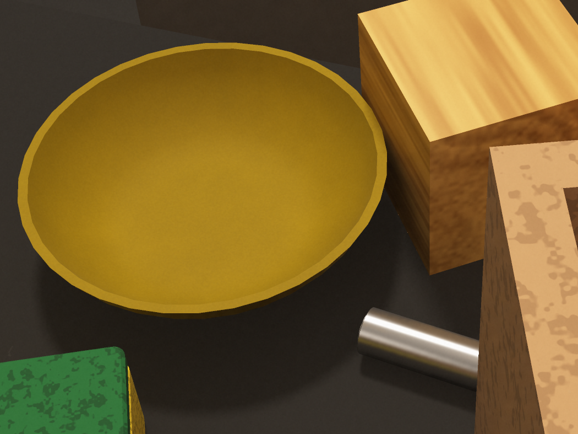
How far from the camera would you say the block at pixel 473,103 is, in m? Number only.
0.366
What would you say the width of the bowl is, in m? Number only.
0.112
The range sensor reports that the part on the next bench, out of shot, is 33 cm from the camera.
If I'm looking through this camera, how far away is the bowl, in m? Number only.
0.428
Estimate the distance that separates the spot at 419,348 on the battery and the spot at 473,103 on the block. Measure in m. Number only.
0.071
